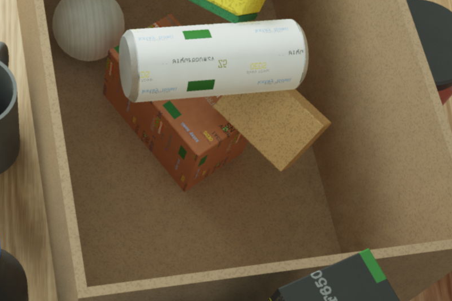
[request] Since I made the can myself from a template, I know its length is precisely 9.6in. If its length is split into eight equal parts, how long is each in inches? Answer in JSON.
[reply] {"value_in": 1.2}
